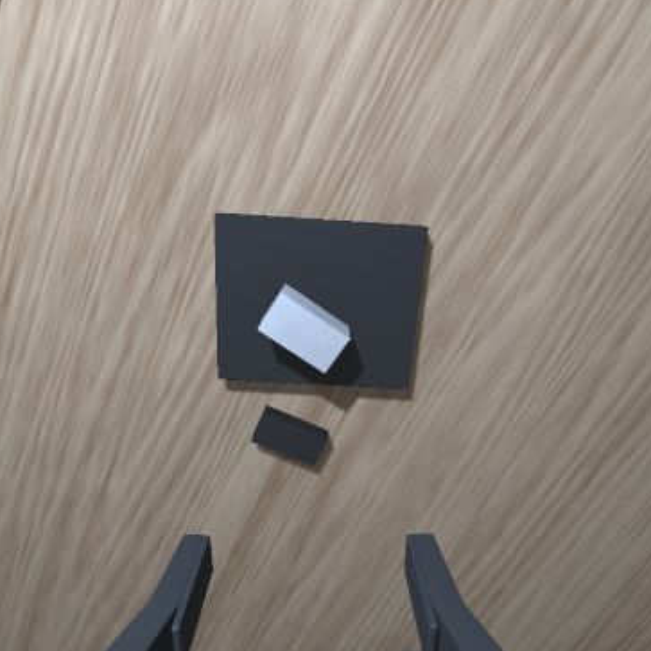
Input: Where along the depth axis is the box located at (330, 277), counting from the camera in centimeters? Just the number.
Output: 43.7
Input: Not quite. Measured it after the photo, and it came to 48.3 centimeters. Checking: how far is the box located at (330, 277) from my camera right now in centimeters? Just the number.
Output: 48.3
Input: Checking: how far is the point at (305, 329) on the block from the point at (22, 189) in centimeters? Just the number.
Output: 28.7
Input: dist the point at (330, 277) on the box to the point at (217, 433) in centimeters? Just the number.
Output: 21.1
